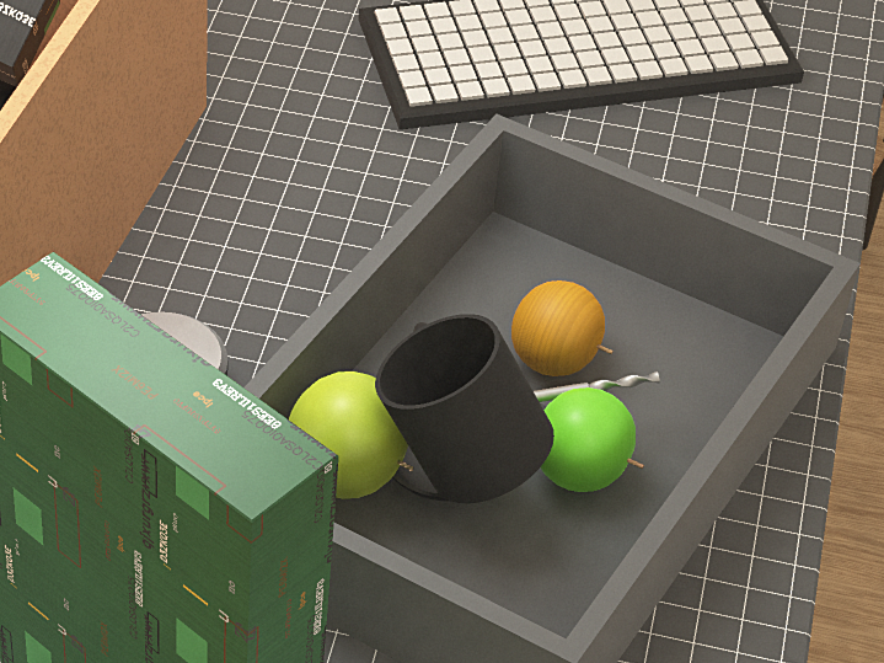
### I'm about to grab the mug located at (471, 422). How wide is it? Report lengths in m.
0.08 m

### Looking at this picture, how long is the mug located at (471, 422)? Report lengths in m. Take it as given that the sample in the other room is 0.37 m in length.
0.11 m

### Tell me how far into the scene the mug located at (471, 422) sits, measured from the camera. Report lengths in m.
1.31 m

